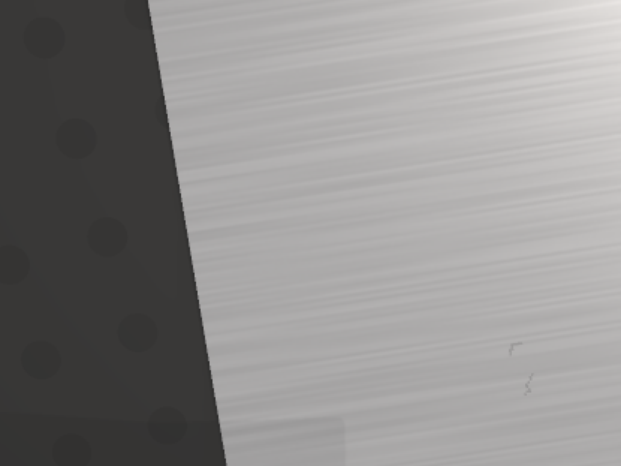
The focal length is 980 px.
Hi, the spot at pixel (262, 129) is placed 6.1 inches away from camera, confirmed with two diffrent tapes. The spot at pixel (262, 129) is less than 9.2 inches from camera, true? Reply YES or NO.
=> YES
